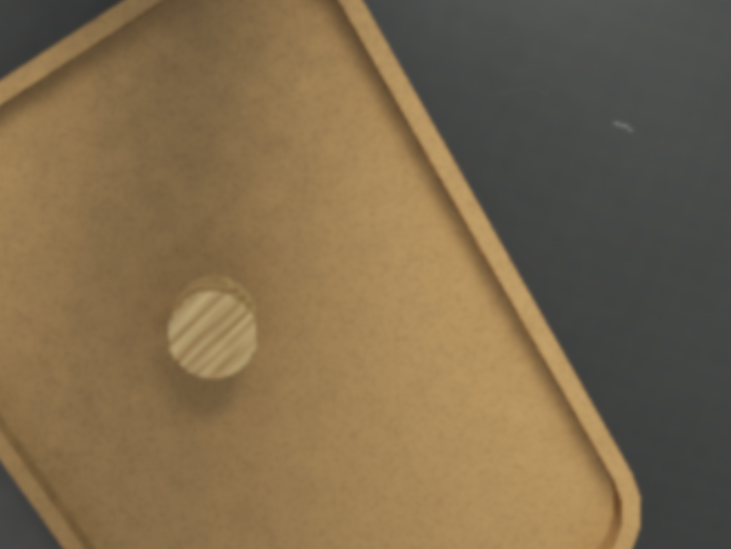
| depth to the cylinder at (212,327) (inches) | 10.6 |
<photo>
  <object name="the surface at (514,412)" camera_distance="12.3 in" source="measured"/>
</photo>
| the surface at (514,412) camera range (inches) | 12.3 |
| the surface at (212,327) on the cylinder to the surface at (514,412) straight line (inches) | 4.3 |
